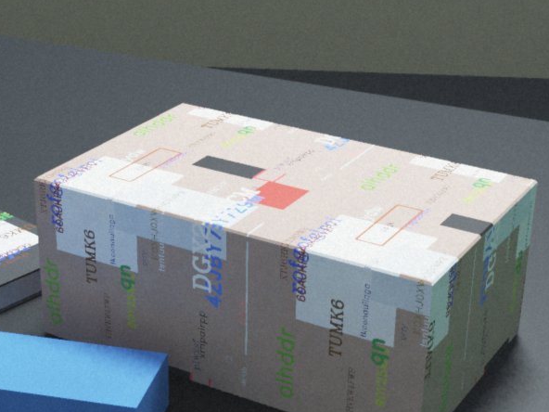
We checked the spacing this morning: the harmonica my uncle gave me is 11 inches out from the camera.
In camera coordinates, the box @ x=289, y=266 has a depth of 17 inches.
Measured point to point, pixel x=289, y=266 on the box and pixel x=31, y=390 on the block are 4 inches apart.
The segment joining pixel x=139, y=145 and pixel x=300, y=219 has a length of 4 inches.
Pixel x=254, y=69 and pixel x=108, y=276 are 120 inches apart.
